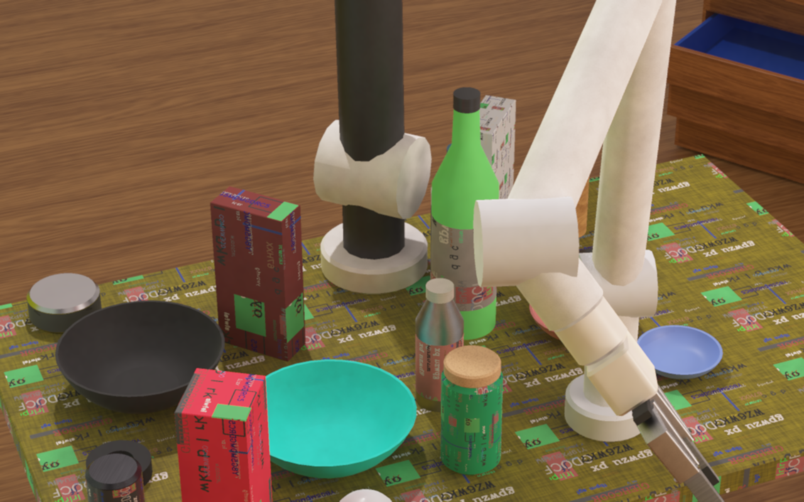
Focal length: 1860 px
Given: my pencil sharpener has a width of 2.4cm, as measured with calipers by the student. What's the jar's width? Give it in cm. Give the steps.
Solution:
Distance ≈ 191.3 cm
Edge pixels: (440, 409), (501, 410)
Size in pixels = √((501 − 440)² + (410 − 409)²) = 61 px
Physical size = distance × size in pixels / focal length = 191.3 × 61 / 1860 = 6.3 cm
